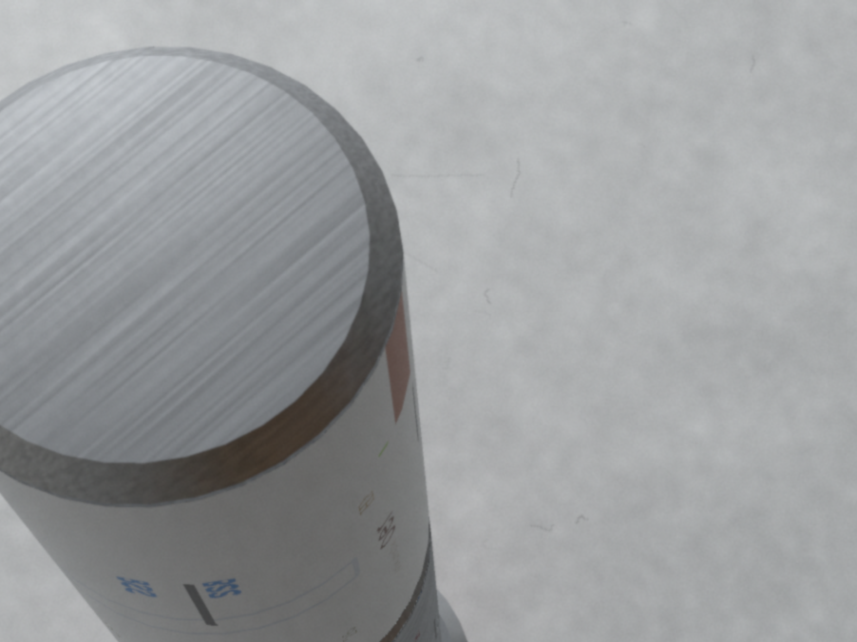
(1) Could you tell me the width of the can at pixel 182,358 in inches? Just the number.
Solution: 2.6
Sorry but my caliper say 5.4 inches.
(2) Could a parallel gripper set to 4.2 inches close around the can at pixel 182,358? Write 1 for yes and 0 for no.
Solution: 0
